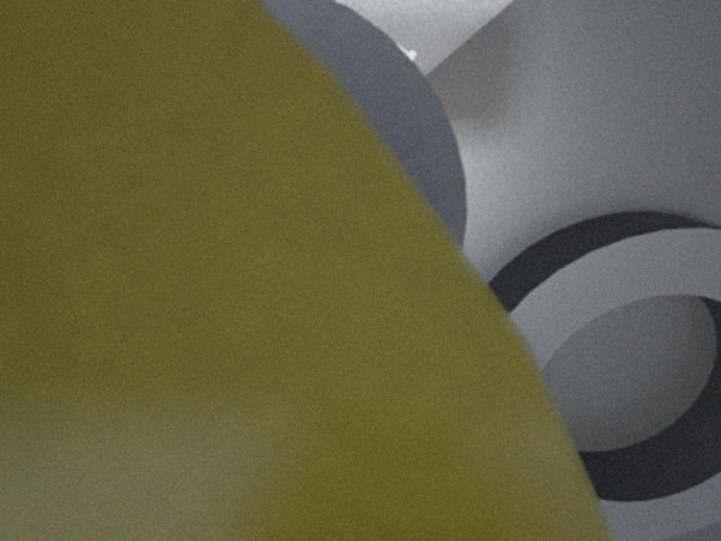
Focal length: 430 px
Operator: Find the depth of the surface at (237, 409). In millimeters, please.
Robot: 4
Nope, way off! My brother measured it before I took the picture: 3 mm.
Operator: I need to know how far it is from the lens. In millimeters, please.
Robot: 3
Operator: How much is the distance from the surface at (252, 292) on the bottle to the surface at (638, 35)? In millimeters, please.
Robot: 123
